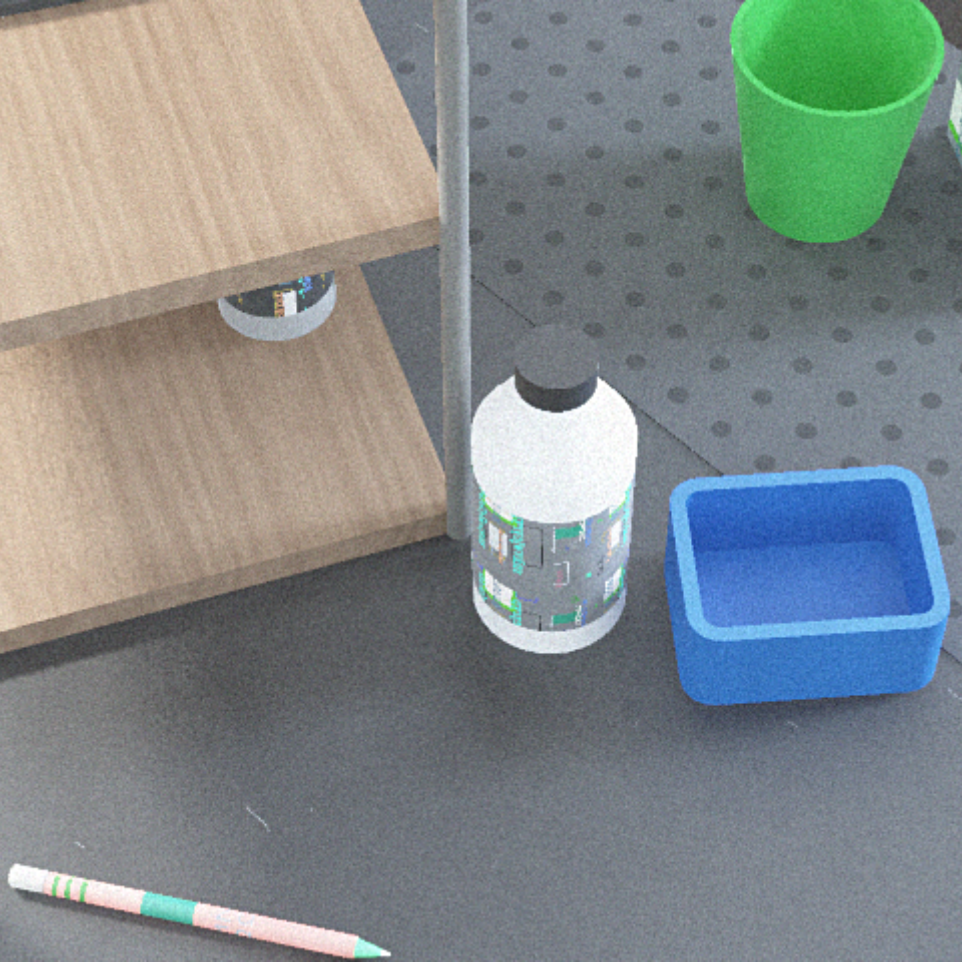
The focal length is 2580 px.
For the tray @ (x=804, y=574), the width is 4 inches.
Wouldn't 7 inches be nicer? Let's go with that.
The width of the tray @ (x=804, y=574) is 4 inches.
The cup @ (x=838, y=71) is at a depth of 45 inches.
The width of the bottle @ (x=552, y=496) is 2 inches.
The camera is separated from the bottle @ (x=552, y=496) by 36 inches.
